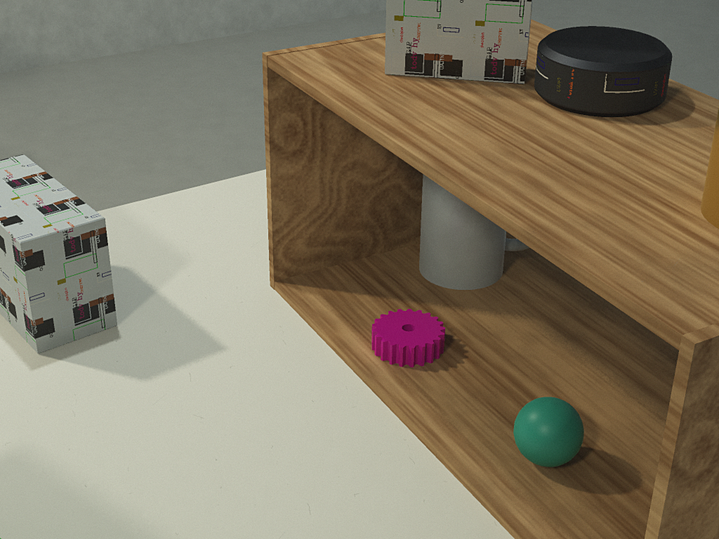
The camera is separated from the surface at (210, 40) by 4.27 m.
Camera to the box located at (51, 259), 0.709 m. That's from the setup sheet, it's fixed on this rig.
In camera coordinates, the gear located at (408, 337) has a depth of 0.714 m.
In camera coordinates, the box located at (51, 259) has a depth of 0.709 m.
